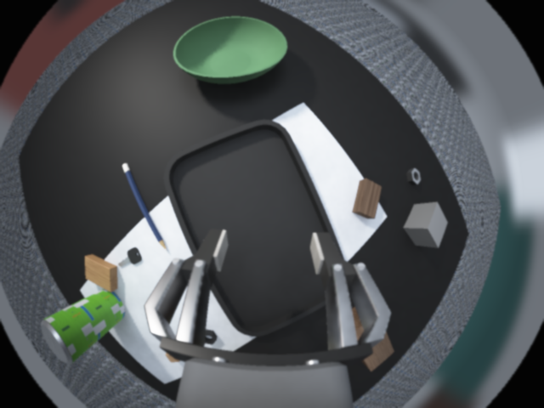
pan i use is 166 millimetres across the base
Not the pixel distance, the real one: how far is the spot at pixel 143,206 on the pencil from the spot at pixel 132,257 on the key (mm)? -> 70 millimetres
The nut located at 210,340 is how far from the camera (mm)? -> 189 millimetres
